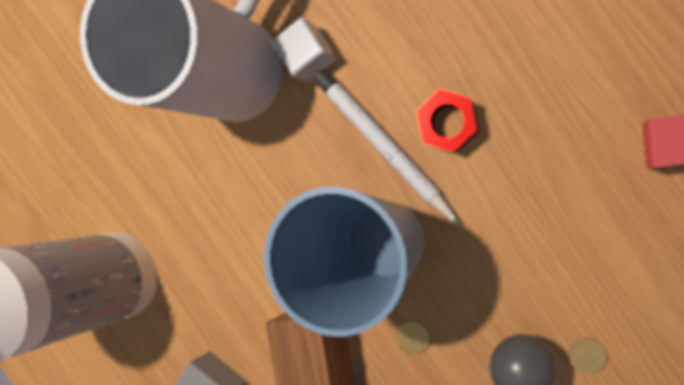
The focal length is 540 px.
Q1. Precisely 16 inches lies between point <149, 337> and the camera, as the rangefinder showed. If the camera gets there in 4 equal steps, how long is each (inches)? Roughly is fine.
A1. 4 inches

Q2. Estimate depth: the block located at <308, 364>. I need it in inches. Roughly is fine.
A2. about 13 inches

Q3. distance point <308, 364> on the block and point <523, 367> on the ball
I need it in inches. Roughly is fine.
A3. about 5 inches

